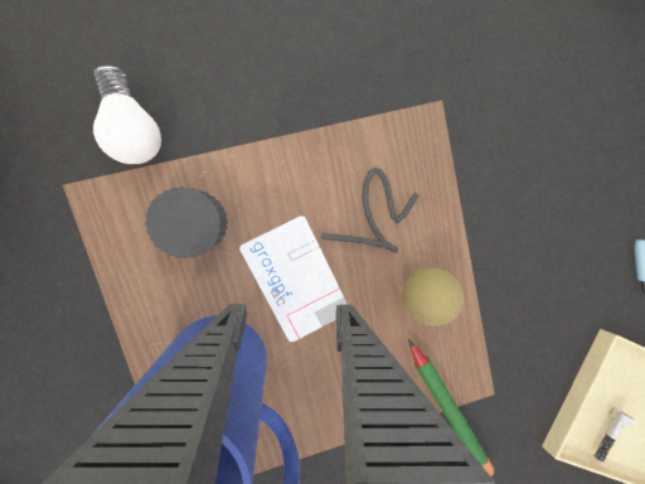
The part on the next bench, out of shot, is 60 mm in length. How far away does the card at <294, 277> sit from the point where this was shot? 227 mm
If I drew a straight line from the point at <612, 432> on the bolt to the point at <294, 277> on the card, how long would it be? 325 mm
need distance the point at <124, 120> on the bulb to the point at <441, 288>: 224 mm
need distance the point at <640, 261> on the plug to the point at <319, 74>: 319 mm
